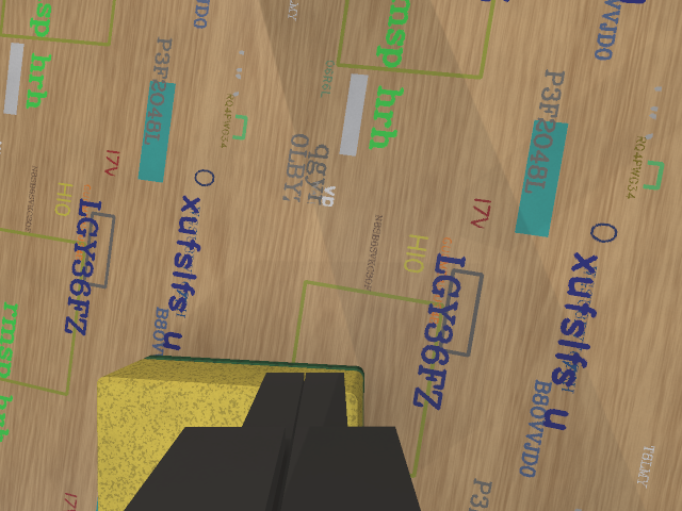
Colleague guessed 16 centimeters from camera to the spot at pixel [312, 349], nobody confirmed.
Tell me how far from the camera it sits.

About 18.3 centimeters.

